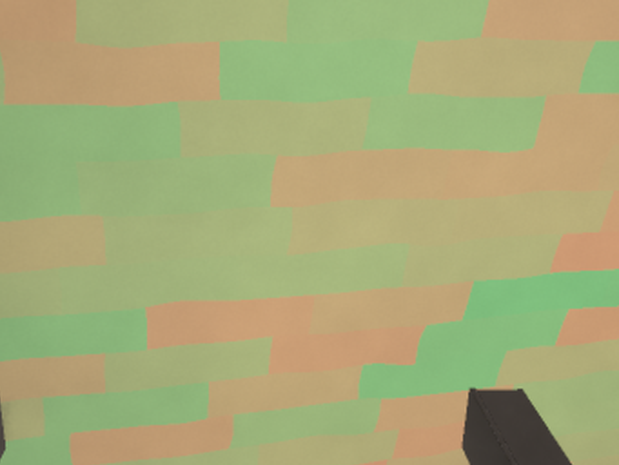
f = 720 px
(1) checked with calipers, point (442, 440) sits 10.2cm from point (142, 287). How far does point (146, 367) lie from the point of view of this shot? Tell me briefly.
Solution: Point (146, 367) sits 16.5cm from the camera.
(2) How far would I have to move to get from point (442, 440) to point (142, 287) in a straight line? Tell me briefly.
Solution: From point (442, 440) to point (142, 287) it is 10.2cm.
